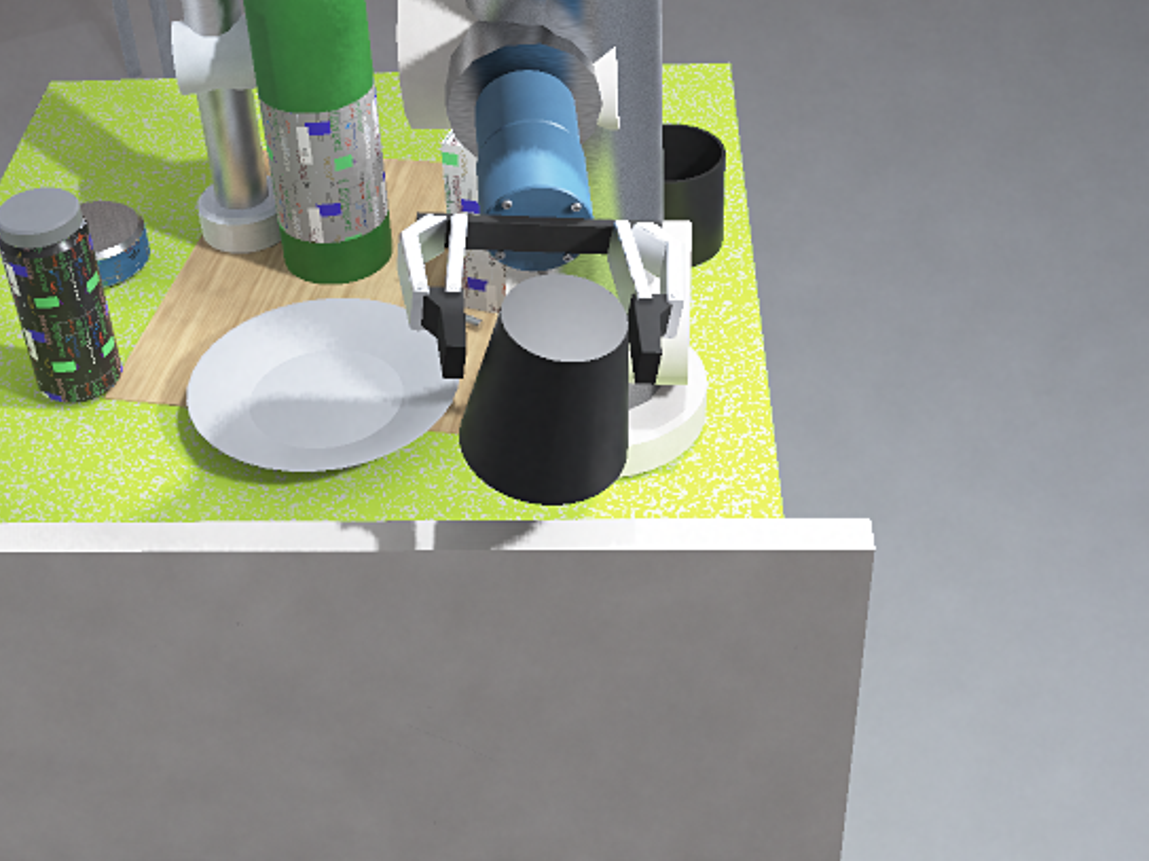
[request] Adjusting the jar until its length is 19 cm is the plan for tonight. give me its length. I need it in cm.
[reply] My estimate is 15.8 cm.
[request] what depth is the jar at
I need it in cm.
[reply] The depth is 120.7 cm.
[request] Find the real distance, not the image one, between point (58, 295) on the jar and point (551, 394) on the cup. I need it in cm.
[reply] Around 56.3 cm.
